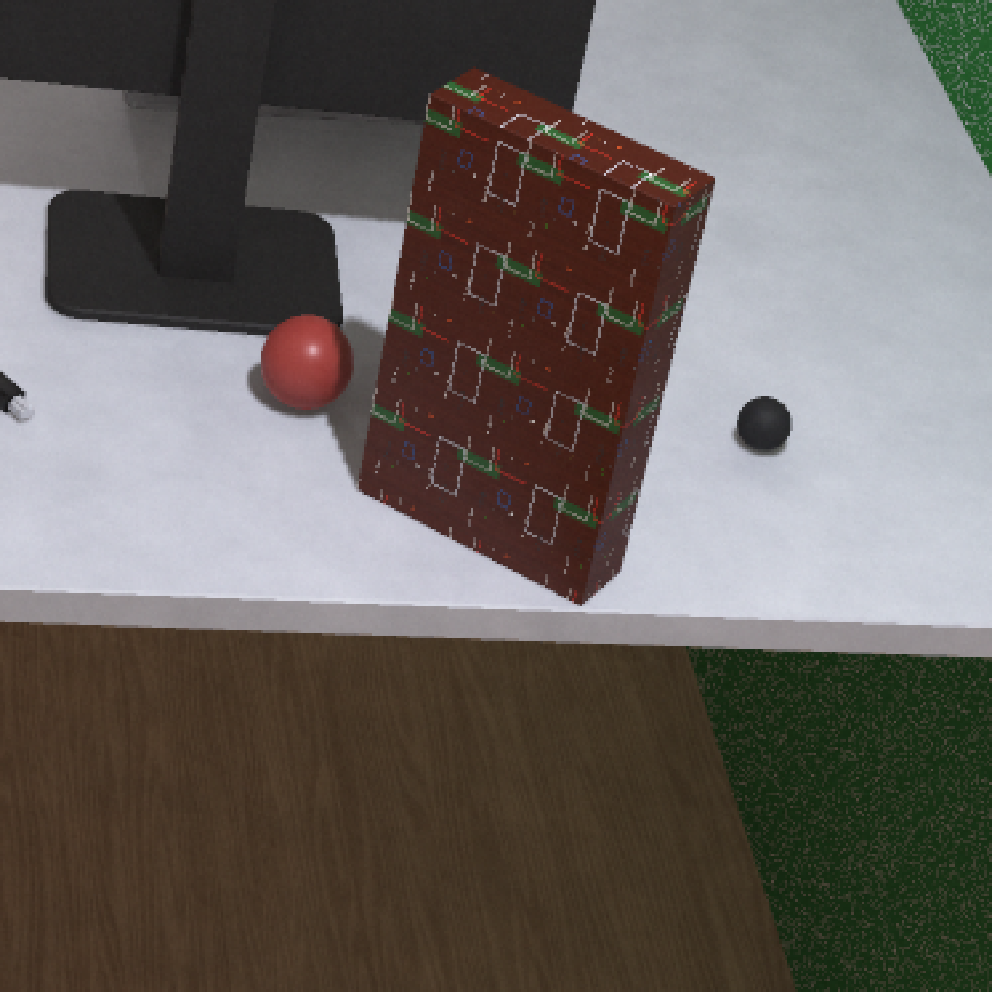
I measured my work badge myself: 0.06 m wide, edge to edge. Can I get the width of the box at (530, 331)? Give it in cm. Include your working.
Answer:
Distance ≈ 213.0 cm
Opposite edges: (393, 304), (669, 371)
Size in pixels = √((669 - 393)² + (371 - 304)²) = 284 px
Focal length ≈ 3240 px
Real size = distance × size in pixels / focal length = 213.0 × 284 / 3240 = 18.7 cm
